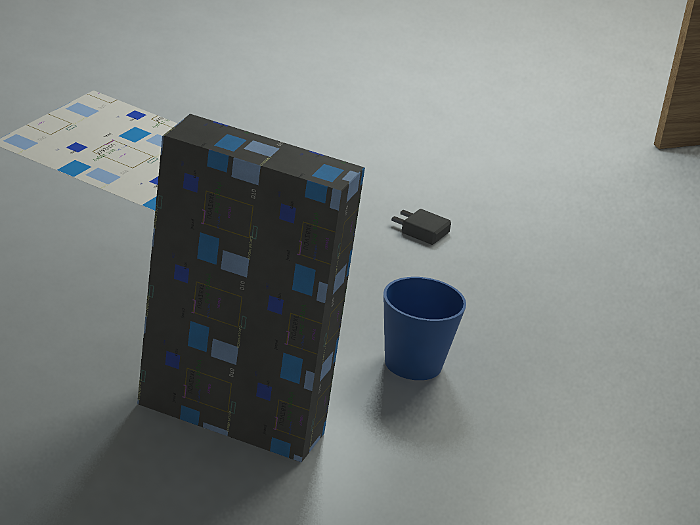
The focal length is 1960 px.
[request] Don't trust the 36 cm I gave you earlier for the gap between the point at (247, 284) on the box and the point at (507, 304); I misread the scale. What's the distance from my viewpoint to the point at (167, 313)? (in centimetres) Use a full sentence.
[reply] Measured from the camera, the point at (167, 313) is 190 cm away.
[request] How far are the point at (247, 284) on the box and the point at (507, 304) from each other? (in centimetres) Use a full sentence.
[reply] A string stretched from the point at (247, 284) on the box to the point at (507, 304) would measure 47 cm.
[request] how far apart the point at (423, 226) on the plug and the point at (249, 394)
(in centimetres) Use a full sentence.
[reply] From the point at (423, 226) on the plug to the point at (249, 394) it is 49 cm.
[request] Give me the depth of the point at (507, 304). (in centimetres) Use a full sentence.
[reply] The point at (507, 304) has a depth from the camera of 223 cm.
